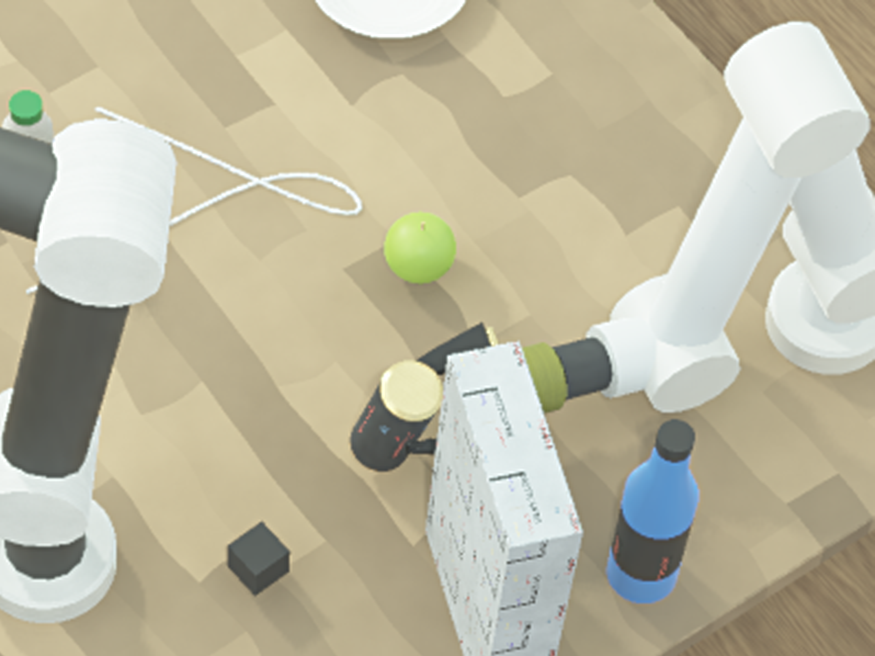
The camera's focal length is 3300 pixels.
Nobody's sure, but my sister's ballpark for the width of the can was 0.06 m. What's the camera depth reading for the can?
approx. 2.73 m
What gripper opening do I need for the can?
approx. 0.05 m
